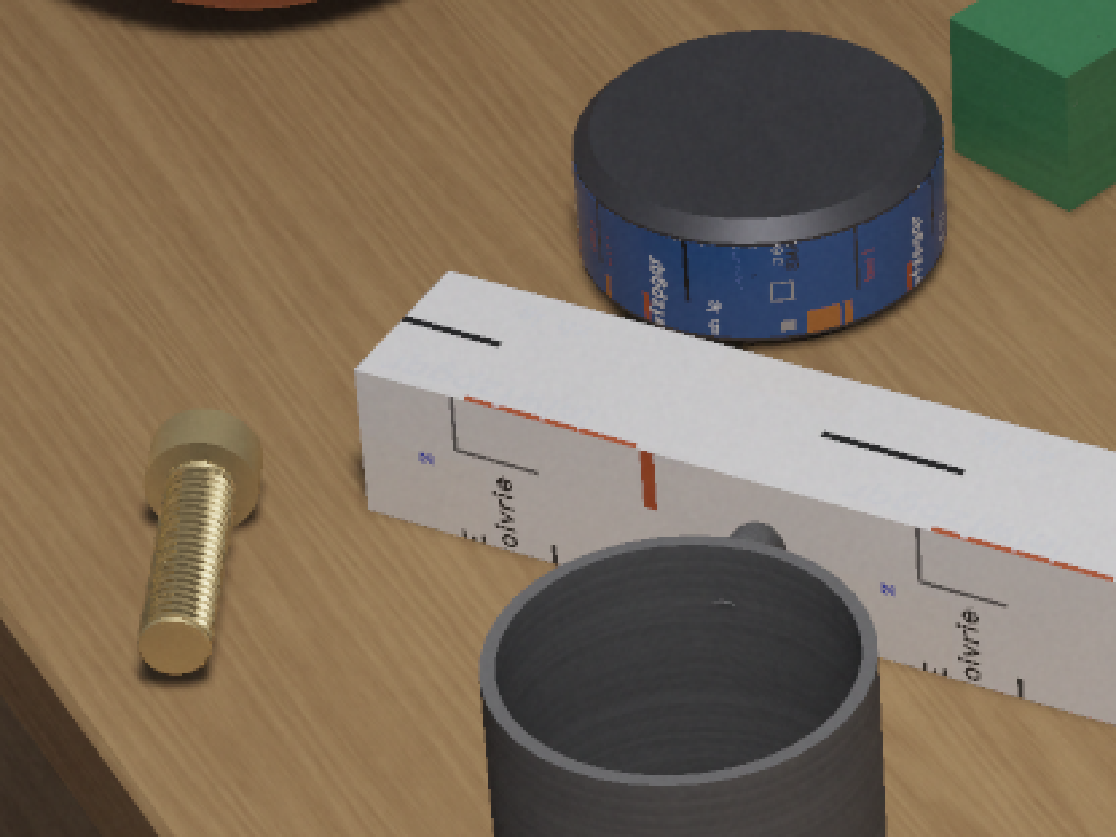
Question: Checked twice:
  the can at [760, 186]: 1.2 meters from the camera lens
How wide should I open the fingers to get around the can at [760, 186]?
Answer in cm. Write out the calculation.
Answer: Depth ~ 120.0 cm (as stated)
Endpoints: (574, 195), (943, 179)
Span in the image = sqrt((943 - 574)**2 + (195 - 179)**2) = 369 px
Focal length ~ 6830 px
Actual span = depth * span in the image / focal length = 120.0 * 369 / 6830 = 6.5 cm
